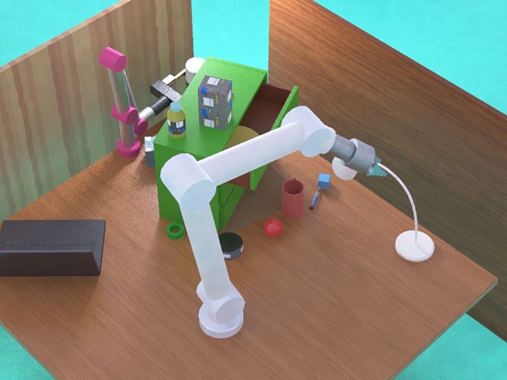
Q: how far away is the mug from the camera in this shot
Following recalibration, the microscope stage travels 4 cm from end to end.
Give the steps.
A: Actual size: about 6.2 cm
Endpoints: (282, 198), (303, 198)
Apparent size = 303 - 282 = 21 px
Focal length: about 1060 px
Distance from the camera = focal length * actual size / apparent size = 1060 * 6.2 / 21 = 313.0 cm
